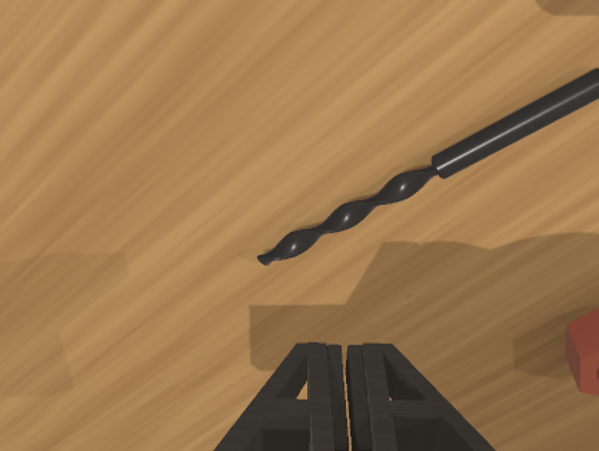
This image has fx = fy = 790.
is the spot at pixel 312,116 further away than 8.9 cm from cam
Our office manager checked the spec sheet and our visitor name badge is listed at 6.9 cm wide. yes
